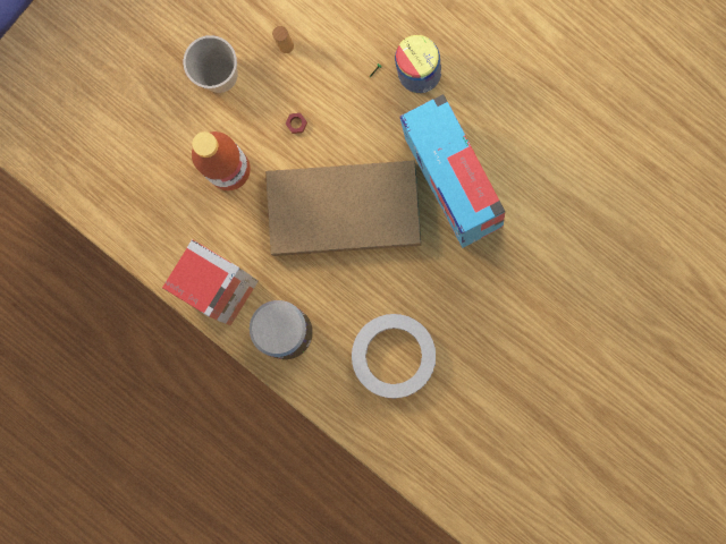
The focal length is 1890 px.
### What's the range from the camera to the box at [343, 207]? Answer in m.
About 2.6 m.

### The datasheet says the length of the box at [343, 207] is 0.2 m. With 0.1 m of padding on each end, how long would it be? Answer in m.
0.4 m.

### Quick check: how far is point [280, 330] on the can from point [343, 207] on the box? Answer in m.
About 0.2 m.

